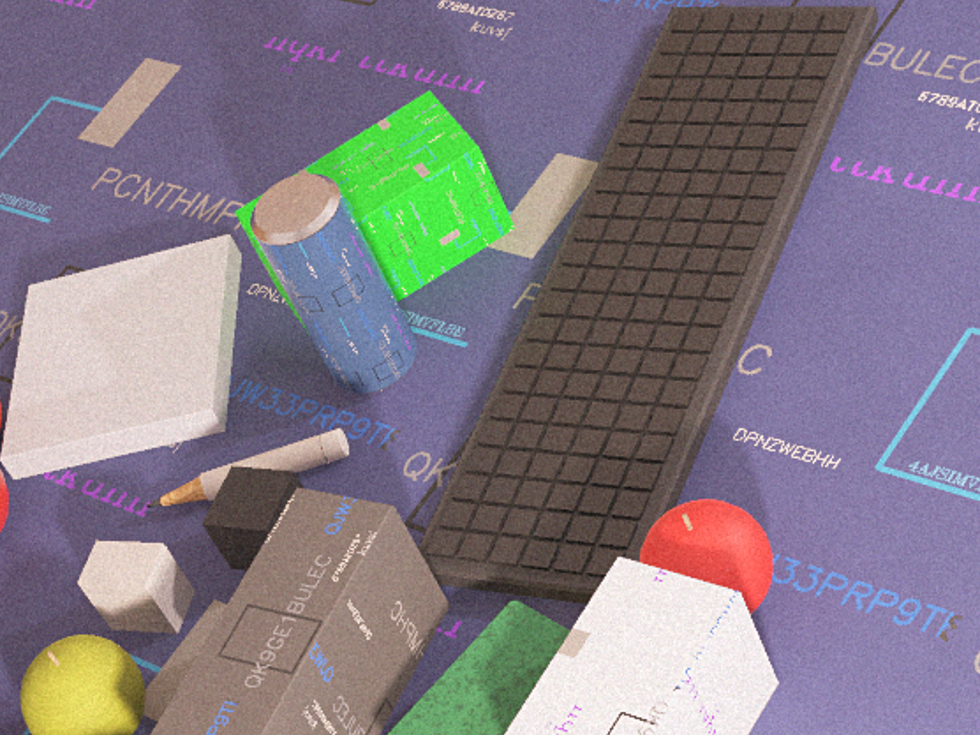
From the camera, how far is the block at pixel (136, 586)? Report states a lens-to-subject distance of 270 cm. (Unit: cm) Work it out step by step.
Depth = 270.0 cm (as stated)
Answer: 270.0 cm
